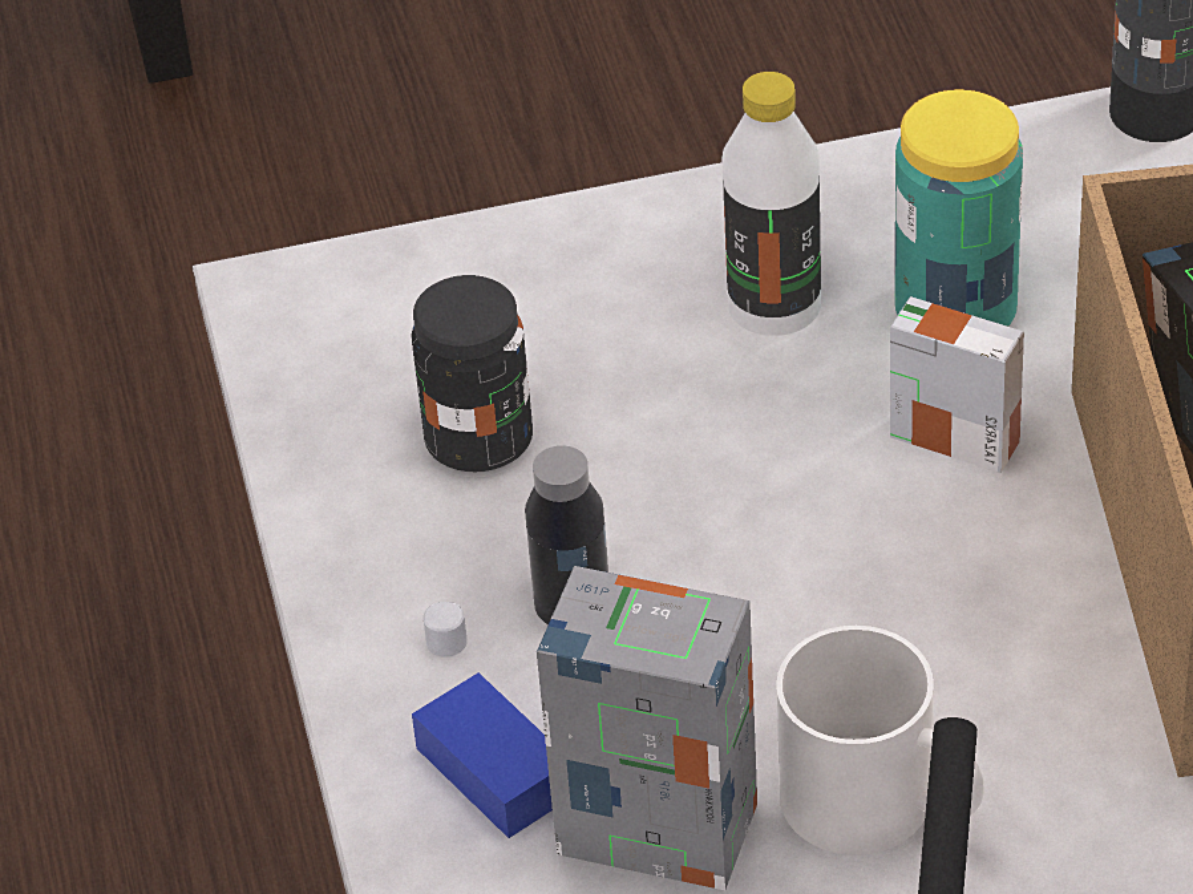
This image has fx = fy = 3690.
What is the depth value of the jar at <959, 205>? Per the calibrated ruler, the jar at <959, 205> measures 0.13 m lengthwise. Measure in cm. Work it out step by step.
Actual size = 13.0 cm (from the question)
Endpoints: (957, 309), (959, 90)
Size in pixels = sqrt((959 - 957)^2 + (309 - 90)^2) = 219 px
Distance from the camera = focal length * actual size / size in pixels = 3690 * 13.0 / 219 = 219.0 cm
